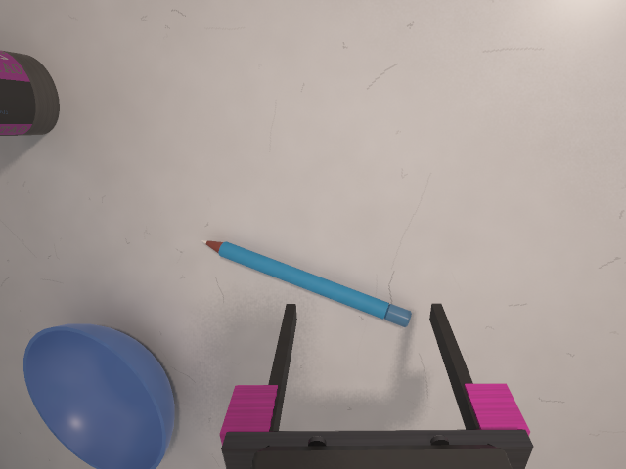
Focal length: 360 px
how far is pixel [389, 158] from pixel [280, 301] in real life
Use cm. Roughly 11.7 cm
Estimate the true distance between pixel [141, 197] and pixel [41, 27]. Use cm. Roughly 12.1 cm
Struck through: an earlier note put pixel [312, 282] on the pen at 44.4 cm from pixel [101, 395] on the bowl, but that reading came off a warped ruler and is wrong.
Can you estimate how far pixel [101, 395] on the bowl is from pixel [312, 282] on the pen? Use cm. Roughly 24 cm
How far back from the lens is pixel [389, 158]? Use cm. Roughly 18.5 cm
